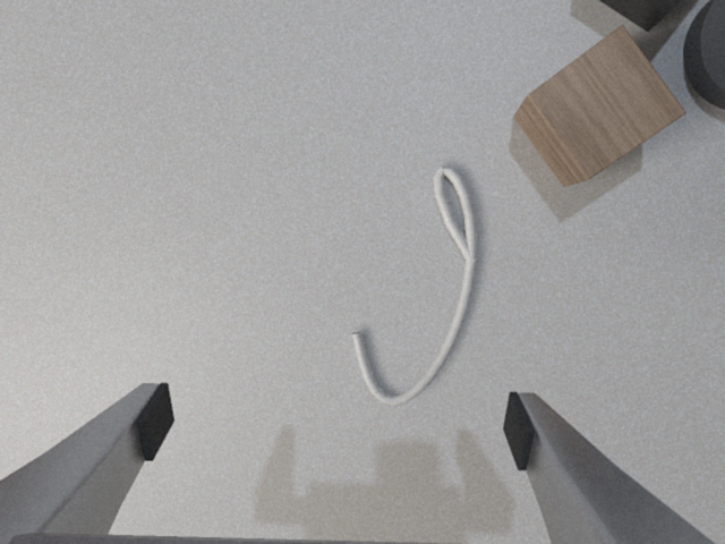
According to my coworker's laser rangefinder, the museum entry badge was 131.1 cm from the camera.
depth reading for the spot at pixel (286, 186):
32.1 cm
